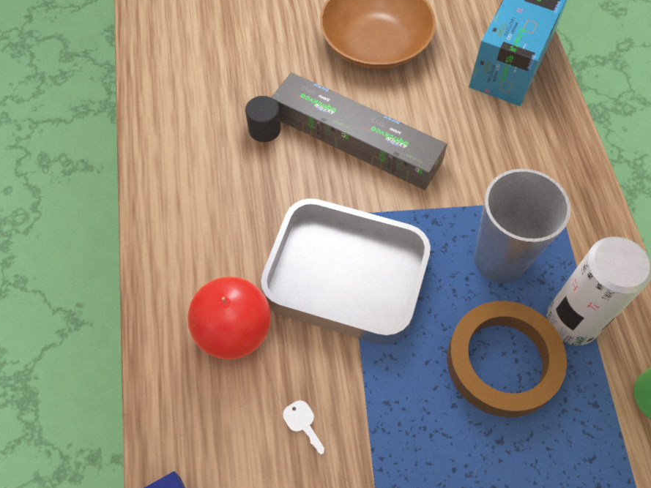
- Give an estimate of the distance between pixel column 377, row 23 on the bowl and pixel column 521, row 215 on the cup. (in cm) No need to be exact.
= 33
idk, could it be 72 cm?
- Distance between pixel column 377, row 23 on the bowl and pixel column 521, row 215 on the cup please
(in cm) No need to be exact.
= 33
